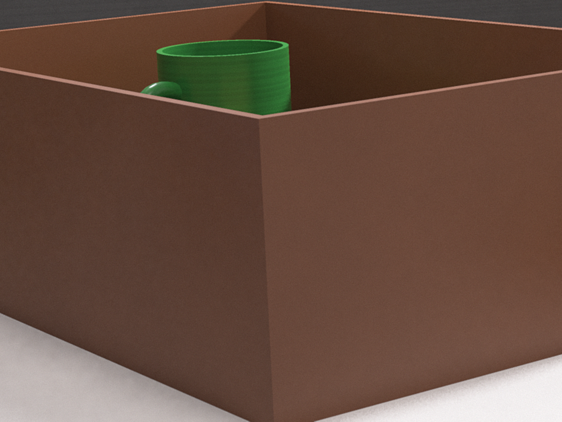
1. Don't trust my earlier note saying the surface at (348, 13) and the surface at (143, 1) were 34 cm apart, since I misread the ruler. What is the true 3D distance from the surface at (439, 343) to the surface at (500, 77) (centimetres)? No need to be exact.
25 cm
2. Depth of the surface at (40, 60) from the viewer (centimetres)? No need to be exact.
102 cm
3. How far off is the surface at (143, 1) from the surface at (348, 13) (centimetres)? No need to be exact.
36 cm
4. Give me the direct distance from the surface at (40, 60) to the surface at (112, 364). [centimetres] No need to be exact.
29 cm
